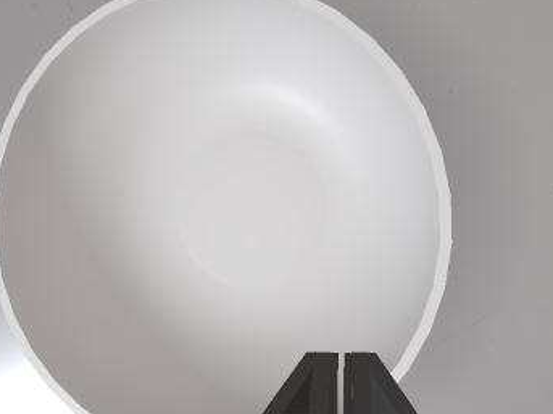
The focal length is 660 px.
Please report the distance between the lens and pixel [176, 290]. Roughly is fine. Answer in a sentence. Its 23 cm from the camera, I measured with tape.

Seen from the camera, pixel [176, 290] lies at a depth of 23 cm.

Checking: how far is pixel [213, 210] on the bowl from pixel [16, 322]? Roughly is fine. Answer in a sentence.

A string stretched from pixel [213, 210] on the bowl to pixel [16, 322] would measure 7 cm.

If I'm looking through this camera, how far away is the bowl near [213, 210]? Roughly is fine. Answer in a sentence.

In camera coordinates, the bowl near [213, 210] has a depth of 23 cm.

